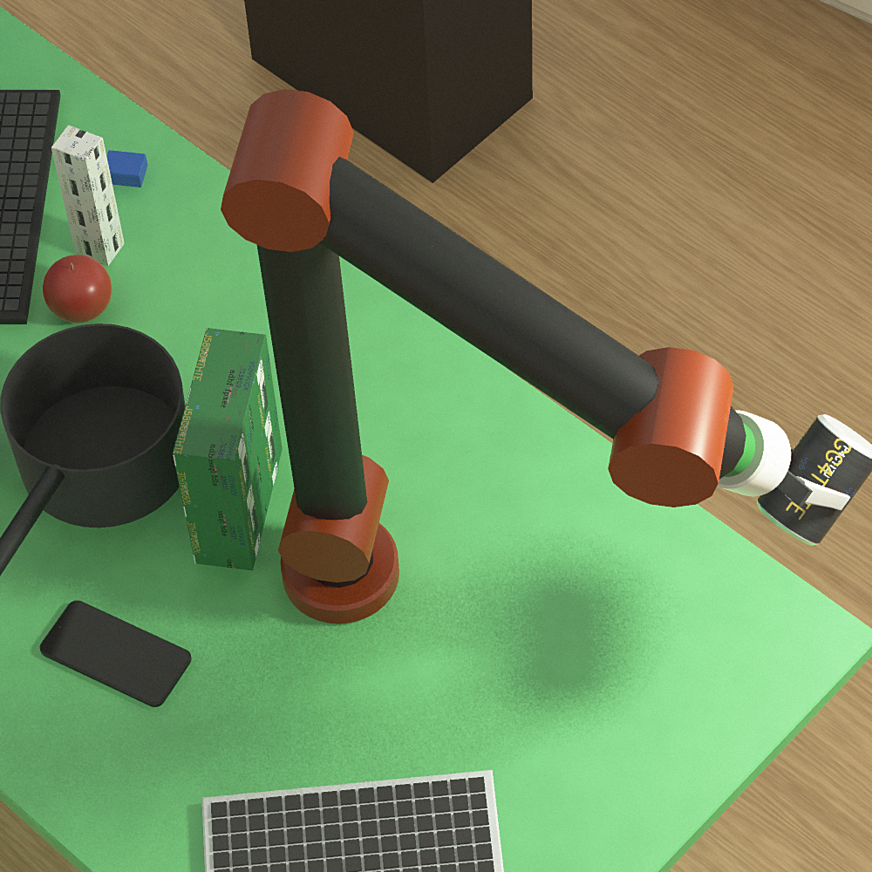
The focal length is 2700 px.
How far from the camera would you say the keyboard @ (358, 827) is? 2.75 m.
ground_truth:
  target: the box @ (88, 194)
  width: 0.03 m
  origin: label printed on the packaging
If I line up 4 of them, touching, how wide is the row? 0.12 m.
